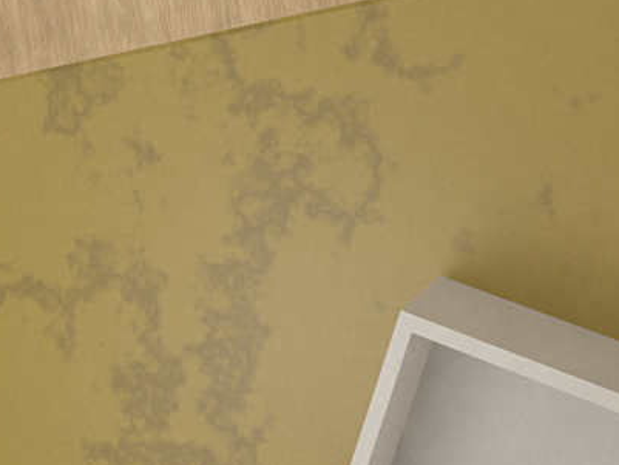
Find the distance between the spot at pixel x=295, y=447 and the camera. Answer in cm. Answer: That's 29.7 cm.
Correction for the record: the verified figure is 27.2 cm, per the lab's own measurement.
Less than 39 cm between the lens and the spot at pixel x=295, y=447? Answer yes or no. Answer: Yes
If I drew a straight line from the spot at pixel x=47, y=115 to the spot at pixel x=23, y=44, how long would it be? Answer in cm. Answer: 103.5 cm
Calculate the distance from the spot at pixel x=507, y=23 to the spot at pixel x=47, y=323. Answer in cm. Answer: It comes to 17.5 cm.
